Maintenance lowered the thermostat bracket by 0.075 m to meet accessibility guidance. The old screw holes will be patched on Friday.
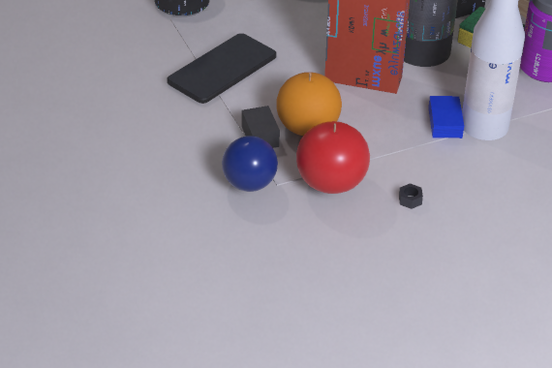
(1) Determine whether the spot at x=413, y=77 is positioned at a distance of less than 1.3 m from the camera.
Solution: No
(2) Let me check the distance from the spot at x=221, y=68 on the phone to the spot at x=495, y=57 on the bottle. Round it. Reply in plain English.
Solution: The segment joining the spot at x=221, y=68 on the phone and the spot at x=495, y=57 on the bottle has a length of 0.4 m.
